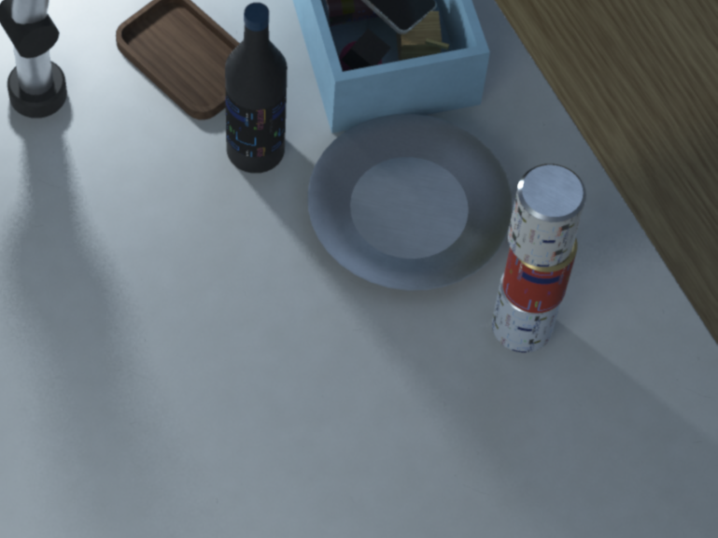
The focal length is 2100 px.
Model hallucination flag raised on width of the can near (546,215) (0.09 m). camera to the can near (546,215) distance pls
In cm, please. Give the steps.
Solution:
True size ≈ 7.2 cm
Edge pixels: (514, 207), (579, 223)
Size in the image = √((579 - 514)² + (223 - 207)²) = 67 px
Depth = focal length × true size / size in the image = 2100 × 7.2 / 67 = 225.7 cm
